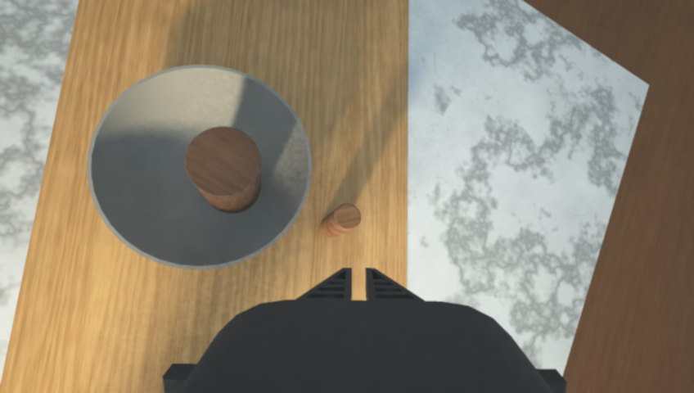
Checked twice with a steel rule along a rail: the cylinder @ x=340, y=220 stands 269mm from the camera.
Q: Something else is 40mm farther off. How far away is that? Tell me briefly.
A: Going by the figure you gave, it's 309mm.
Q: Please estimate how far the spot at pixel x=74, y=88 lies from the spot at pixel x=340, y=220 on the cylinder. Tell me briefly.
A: Straight line: 253mm.
